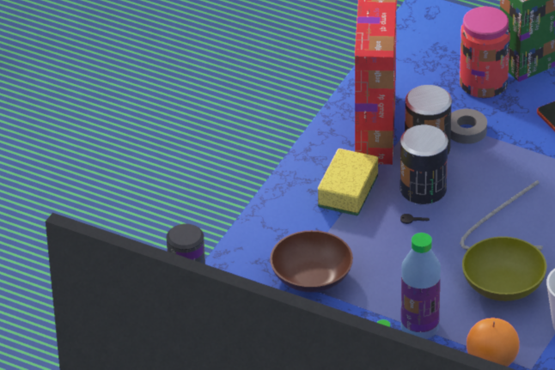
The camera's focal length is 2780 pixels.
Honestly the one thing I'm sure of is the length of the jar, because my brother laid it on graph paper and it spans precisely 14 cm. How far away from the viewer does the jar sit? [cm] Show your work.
True size ≈ 14.0 cm (your figure)
Edges: (483, 97), (486, 7)
Size in pixels = √((486 − 483)² + (97 − 7)²) = 90 px
Depth = focal length × true size / size in pixels = 2780 × 14.0 / 90 = 432.4 cm
